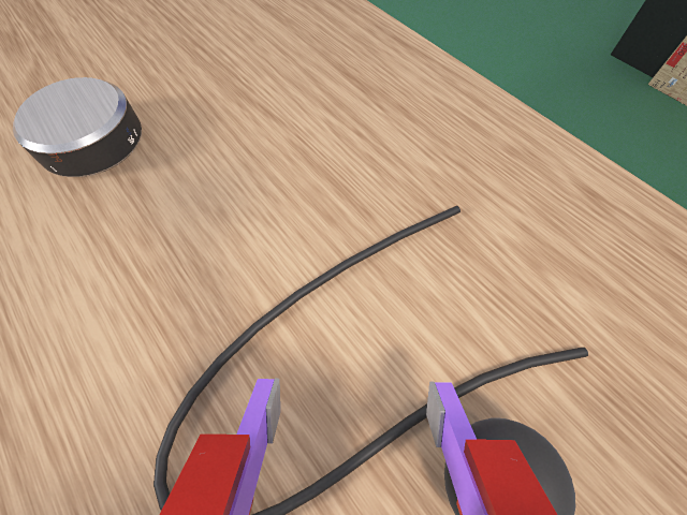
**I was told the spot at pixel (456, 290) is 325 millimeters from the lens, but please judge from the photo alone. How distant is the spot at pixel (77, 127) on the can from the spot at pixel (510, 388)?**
around 355 millimeters

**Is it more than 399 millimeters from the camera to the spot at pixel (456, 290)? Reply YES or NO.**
NO

